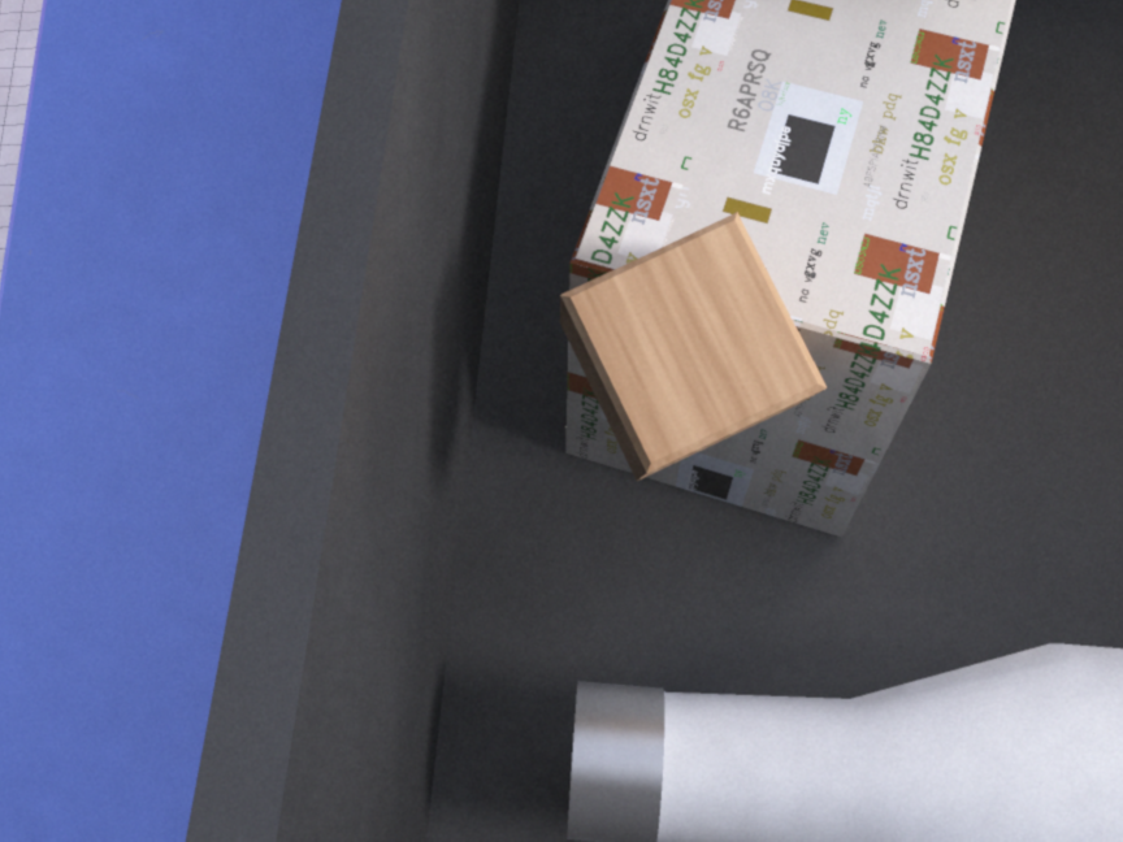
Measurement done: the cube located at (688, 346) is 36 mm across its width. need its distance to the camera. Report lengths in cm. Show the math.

True size ≈ 3.6 cm, as given
Opposite edges: (594, 390), (781, 300)
Apparent size = √((781 - 594)² + (390 - 300)²) = 208 px
Focal length ≈ 1450 px
Distance from the camera = focal length · true size / apparent size = 1450 · 3.6 / 208 = 25.1 cm
